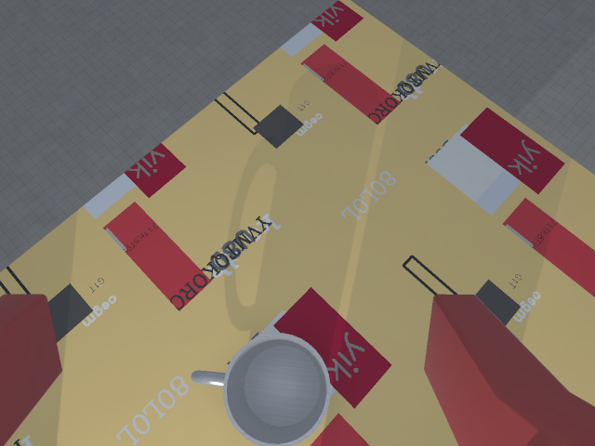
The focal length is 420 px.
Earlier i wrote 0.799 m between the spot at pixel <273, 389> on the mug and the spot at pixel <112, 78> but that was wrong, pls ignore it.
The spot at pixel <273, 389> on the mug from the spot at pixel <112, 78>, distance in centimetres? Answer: About 127.6 centimeters.
